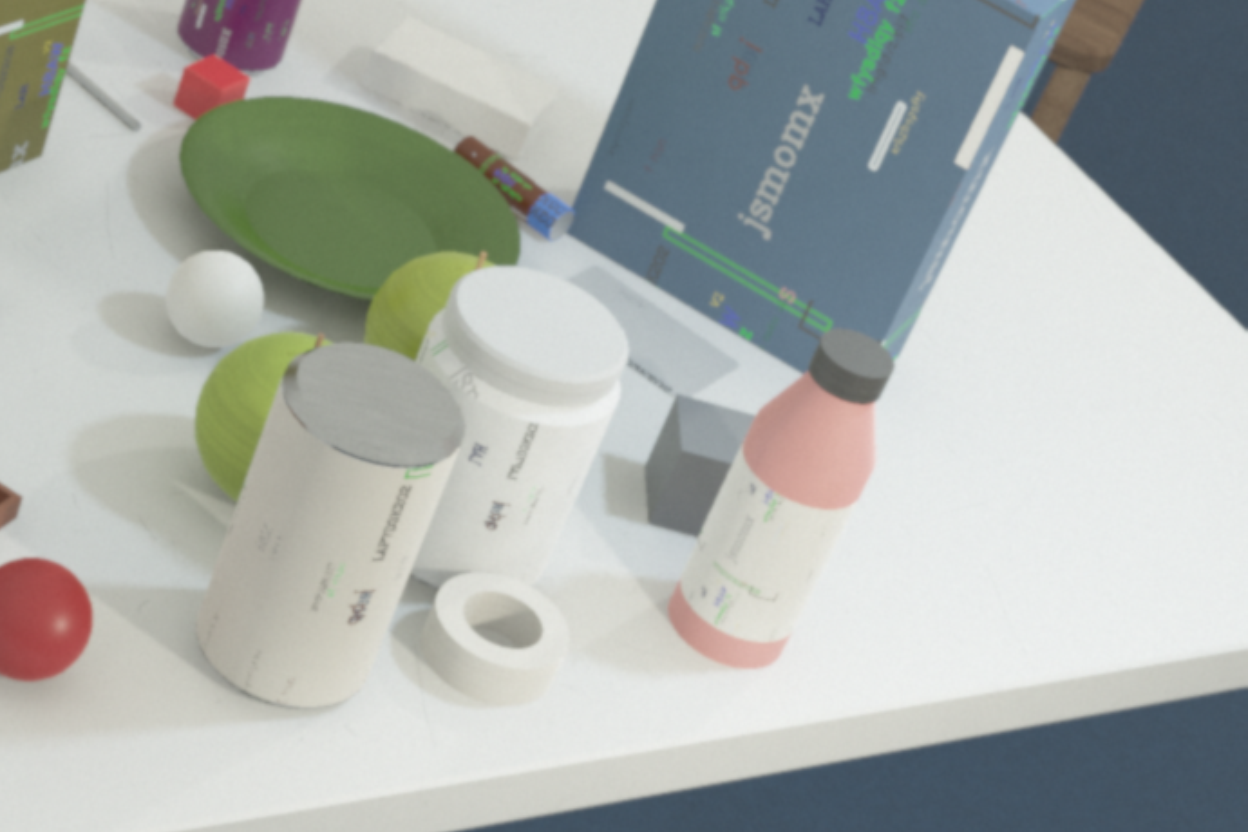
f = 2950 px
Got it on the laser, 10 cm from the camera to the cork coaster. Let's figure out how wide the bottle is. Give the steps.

Depth ~ 113.2 cm
Edge pixels: (731, 469), (844, 525)
Span in pixels = sqrt((844 - 731)**2 + (525 - 469)**2) = 126 px
True span = depth * span in pixels / focal length = 113.2 * 126 / 2950 = 4.8 cm
